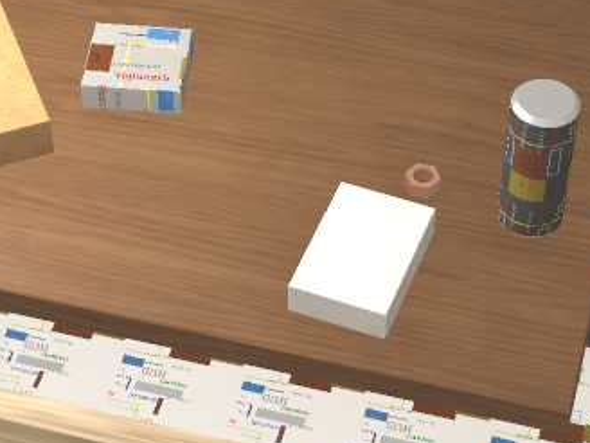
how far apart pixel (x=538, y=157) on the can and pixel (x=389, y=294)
0.5 feet.
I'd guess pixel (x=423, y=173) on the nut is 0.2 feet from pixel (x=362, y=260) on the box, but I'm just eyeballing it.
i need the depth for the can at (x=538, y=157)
4.9 feet.
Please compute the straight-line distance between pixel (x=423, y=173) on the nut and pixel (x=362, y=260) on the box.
0.4 feet.
